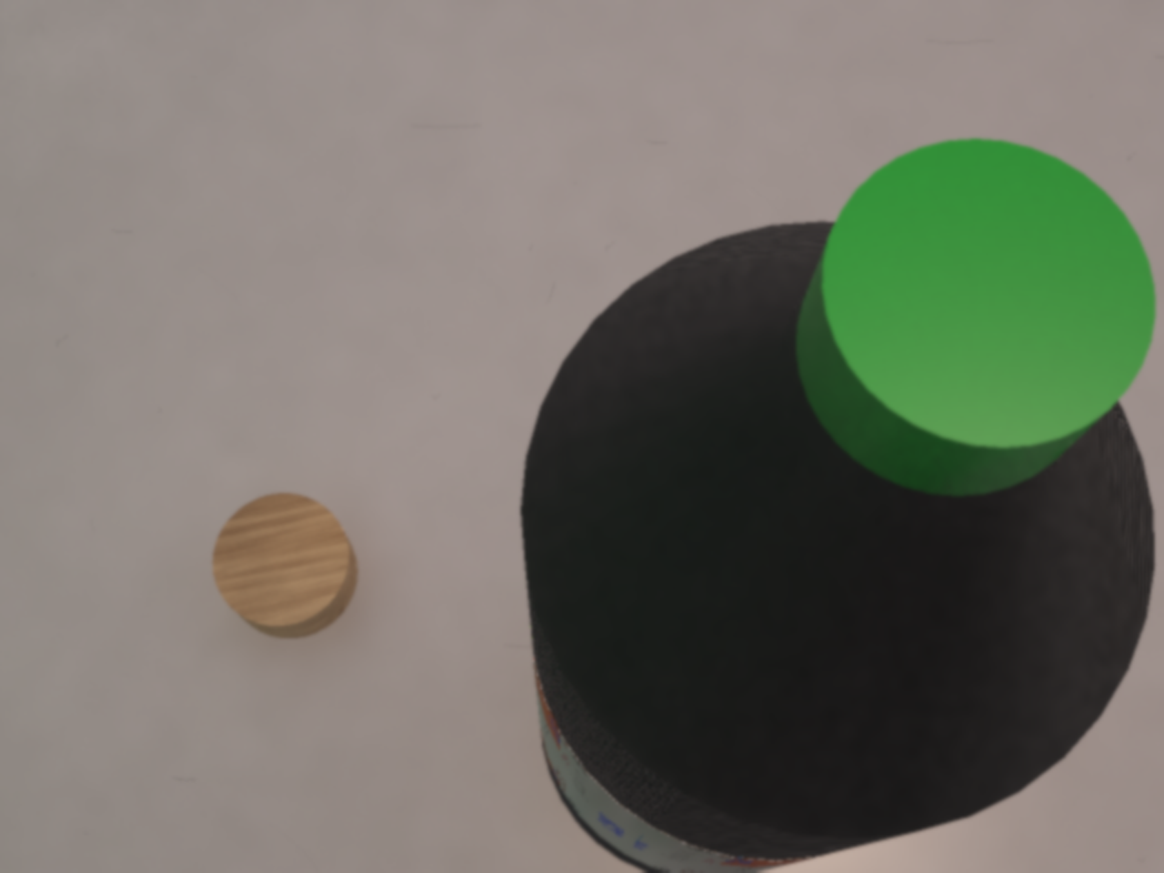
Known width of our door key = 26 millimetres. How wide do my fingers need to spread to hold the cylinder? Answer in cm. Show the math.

Depth ~ 43.0 cm
Edges: (235, 514), (337, 617)
Span in the image = sqrt((337 - 235)**2 + (617 - 514)**2) = 145 px
Focal length ~ 1540 px
Actual span = depth * span in the image / focal length = 43.0 * 145 / 1540 = 4.0 cm
